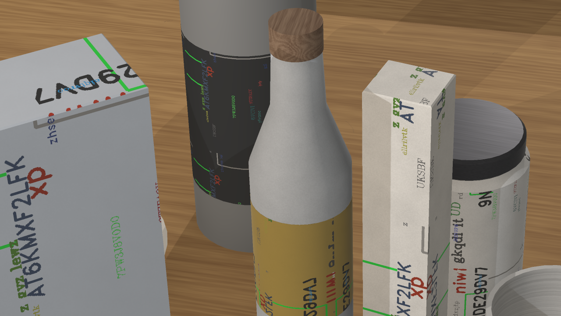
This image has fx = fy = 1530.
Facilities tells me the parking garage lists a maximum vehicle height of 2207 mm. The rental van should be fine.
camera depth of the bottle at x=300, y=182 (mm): 859
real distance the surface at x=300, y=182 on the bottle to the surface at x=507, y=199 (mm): 142
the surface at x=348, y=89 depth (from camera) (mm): 1207
